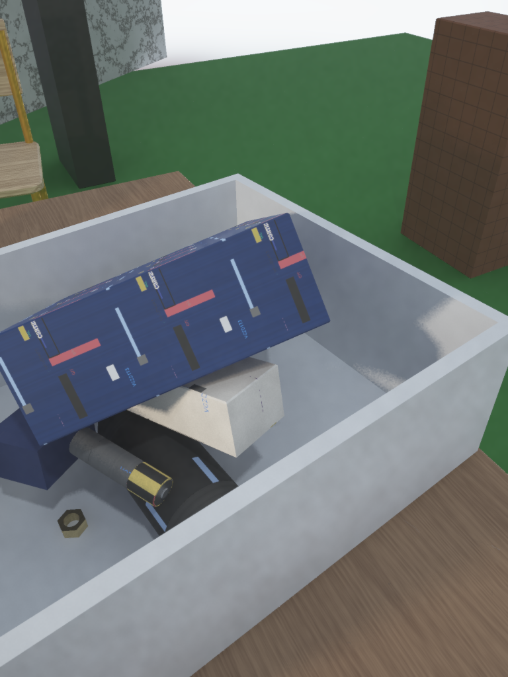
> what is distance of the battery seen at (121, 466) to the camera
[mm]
326 mm
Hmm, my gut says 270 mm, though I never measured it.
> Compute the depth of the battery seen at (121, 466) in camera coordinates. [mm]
326 mm
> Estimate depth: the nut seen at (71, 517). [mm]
376 mm
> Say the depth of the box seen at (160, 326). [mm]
295 mm
